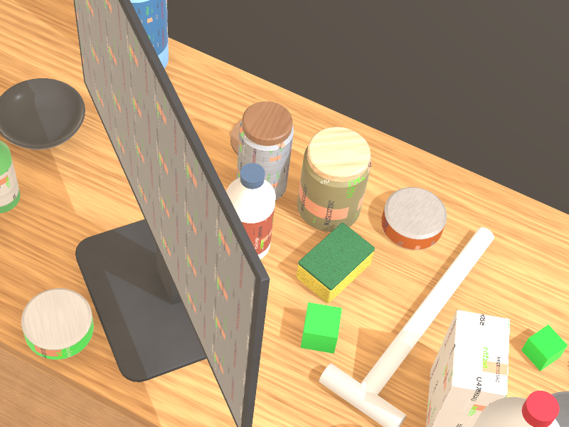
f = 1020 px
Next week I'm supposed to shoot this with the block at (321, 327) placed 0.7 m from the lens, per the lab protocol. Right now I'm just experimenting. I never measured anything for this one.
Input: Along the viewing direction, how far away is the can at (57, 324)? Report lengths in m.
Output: Around 1.2 m.
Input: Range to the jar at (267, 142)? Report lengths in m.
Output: About 1.3 m from the camera.
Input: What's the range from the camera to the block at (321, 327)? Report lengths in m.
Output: Roughly 1.3 m.
